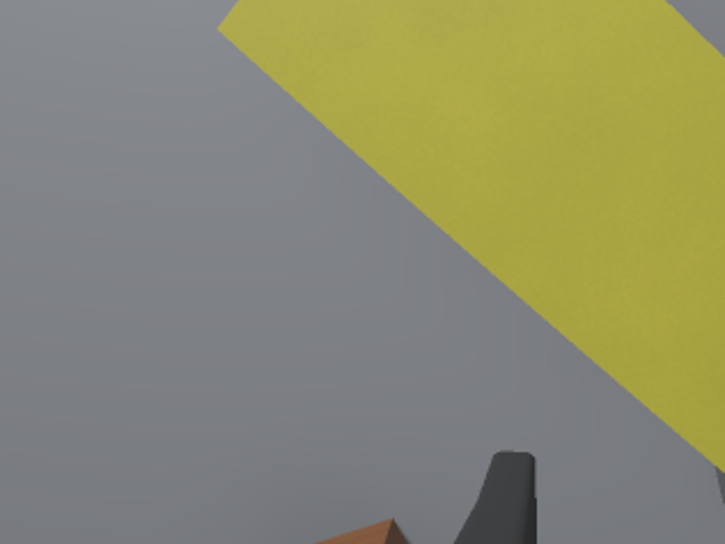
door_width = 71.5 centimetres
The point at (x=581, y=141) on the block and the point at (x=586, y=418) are 9.9 centimetres apart.
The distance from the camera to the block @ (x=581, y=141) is 13.4 centimetres.
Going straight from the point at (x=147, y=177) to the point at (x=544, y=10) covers 12.3 centimetres.
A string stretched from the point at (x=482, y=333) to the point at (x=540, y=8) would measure 9.9 centimetres.
